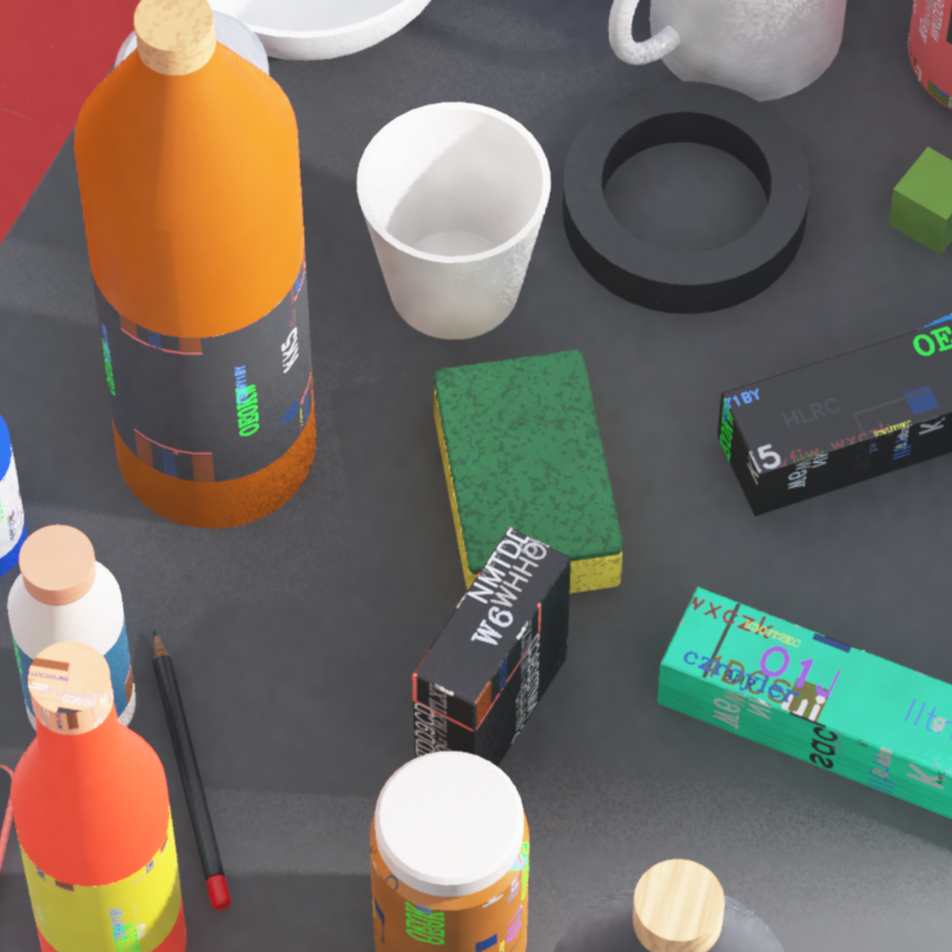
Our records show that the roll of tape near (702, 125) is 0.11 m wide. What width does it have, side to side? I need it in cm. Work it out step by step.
Real size ≈ 11.0 cm, as given
Answer: 11.0 cm
